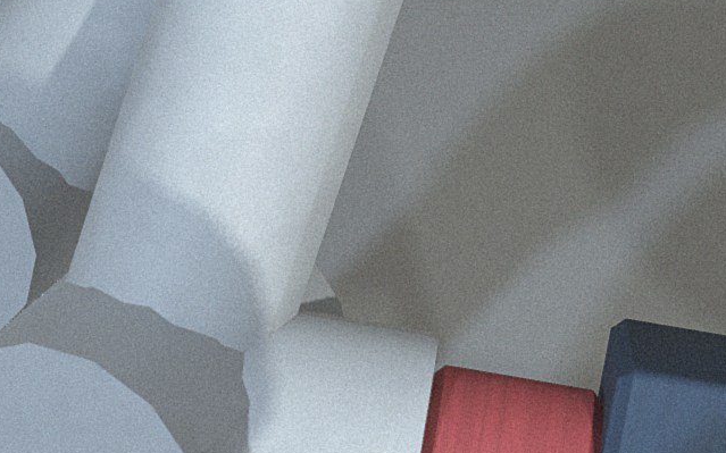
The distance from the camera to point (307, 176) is 0.564 m.
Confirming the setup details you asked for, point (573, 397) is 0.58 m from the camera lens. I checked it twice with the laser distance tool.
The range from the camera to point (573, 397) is 0.58 m.
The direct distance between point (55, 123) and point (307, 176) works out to 0.099 m.
